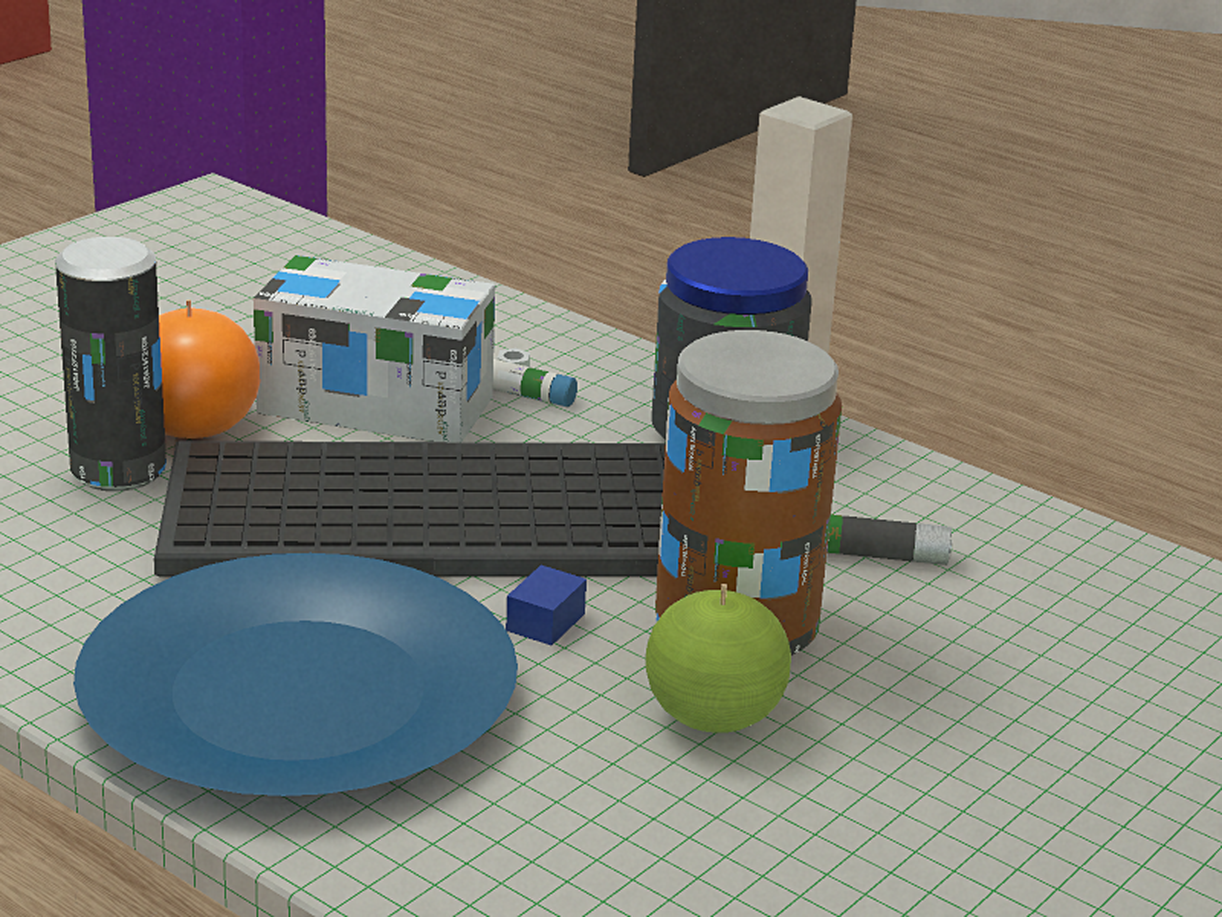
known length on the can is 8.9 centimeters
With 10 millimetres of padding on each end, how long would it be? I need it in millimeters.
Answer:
109
